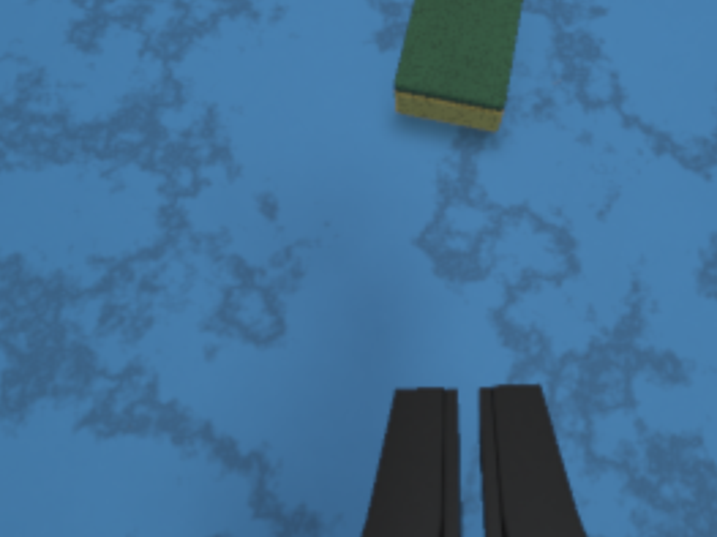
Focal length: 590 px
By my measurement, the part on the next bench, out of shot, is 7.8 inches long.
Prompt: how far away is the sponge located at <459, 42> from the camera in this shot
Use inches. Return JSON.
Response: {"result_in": 11.3}

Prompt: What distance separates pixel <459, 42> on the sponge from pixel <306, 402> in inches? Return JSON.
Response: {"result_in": 7.4}

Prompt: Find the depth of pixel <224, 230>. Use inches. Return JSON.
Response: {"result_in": 11.6}

